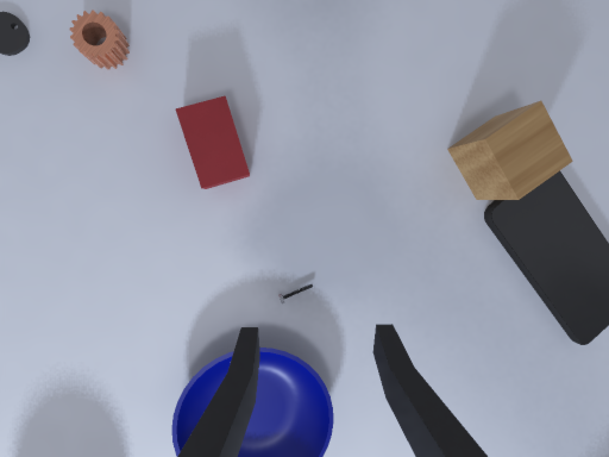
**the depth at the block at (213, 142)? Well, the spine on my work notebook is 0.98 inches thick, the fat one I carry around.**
I'd say 9 inches.

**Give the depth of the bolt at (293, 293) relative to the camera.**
Looks like 10.4 inches.

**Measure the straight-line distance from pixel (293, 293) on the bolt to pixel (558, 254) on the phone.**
I'd say 8.2 inches.

